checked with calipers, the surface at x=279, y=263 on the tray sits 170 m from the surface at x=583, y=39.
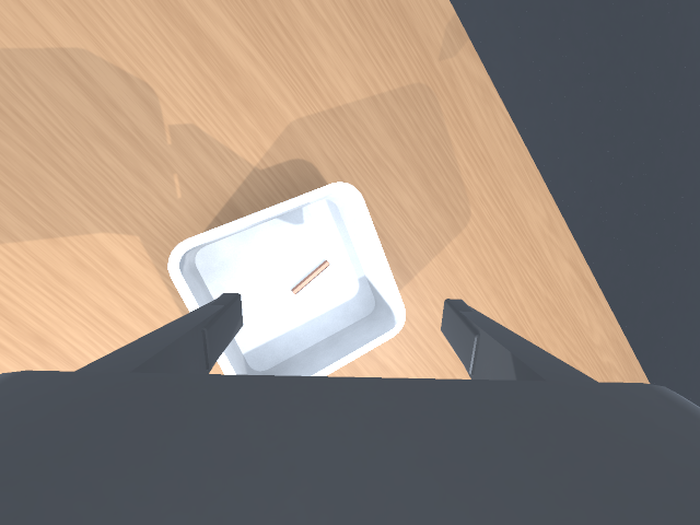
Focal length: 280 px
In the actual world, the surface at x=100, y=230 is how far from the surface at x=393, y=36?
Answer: 27 centimetres
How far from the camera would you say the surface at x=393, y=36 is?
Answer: 24 centimetres
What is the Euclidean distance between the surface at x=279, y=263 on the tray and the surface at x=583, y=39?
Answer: 170 m can't be right. It looks like about 166 centimetres.
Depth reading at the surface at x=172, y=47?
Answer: 19 centimetres
